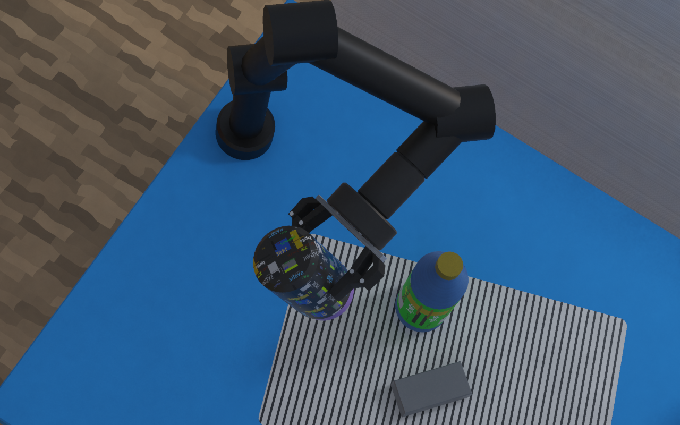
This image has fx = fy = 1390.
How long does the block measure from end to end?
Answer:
0.09 m.
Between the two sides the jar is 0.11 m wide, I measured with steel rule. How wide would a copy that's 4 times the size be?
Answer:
0.44 m.
